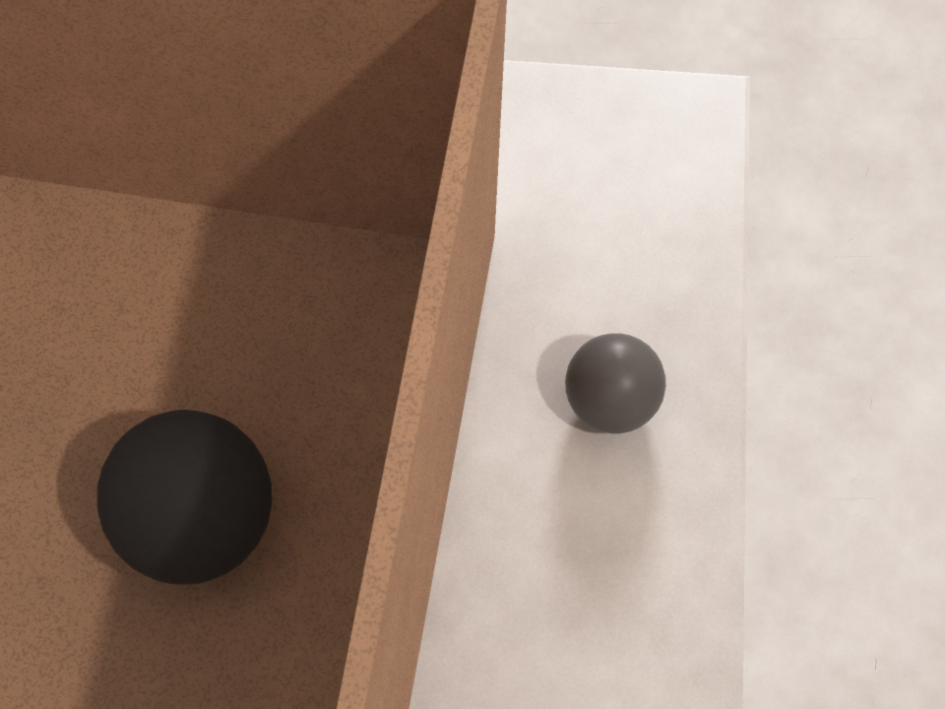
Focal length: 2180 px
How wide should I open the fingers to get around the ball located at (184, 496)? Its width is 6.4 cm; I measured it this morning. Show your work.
Real size ≈ 6.4 cm, as given
Answer: 6.4 cm
